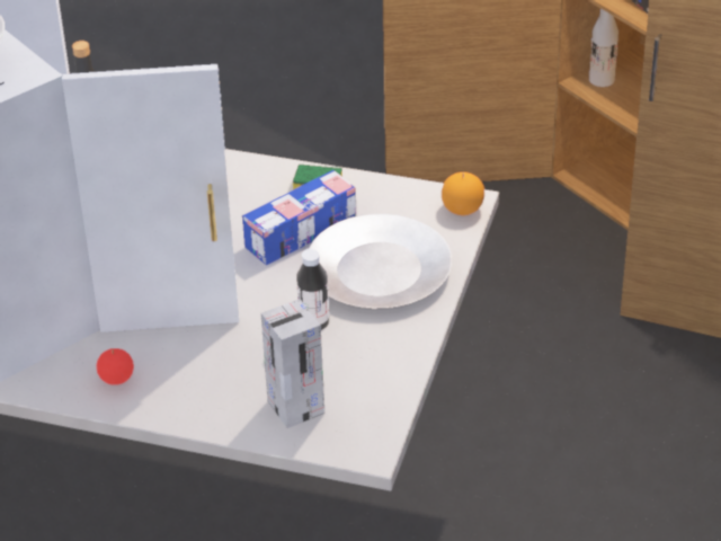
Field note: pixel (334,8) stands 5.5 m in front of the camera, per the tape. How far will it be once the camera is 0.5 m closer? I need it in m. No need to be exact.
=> 5 m
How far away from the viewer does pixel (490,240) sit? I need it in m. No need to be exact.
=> 4.6 m
